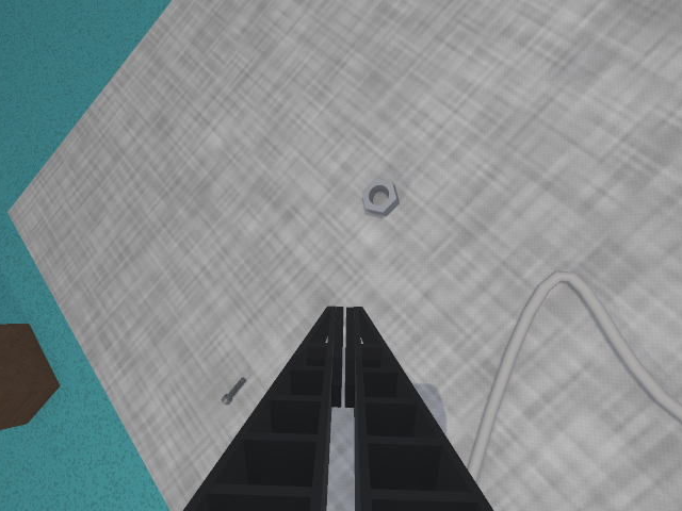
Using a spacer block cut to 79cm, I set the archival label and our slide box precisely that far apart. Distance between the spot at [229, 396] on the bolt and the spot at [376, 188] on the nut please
16.2cm.
